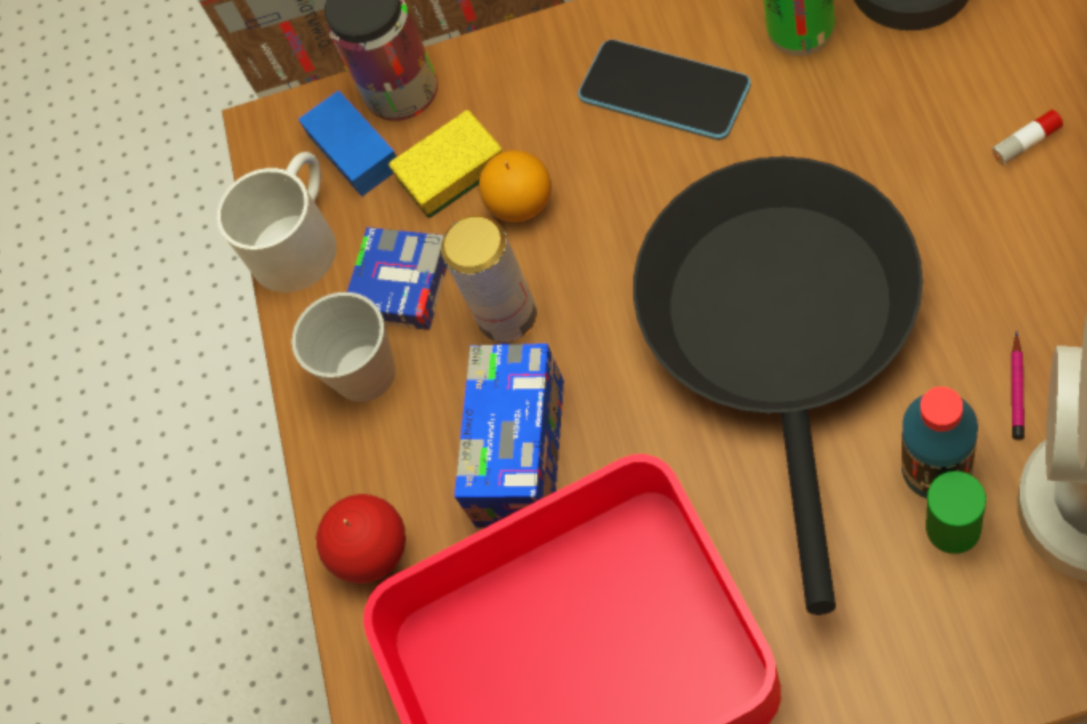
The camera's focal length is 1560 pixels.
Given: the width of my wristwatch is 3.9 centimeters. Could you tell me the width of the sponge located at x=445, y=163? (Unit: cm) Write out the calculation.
Depth ≈ 141.3 cm
Edges: (430, 136), (468, 191)
Apparent span = √((468 - 430)² + (191 - 136)²) = 67 px
Physical span = depth × apparent span / focal length = 141.3 × 67 / 1560 = 6.1 cm
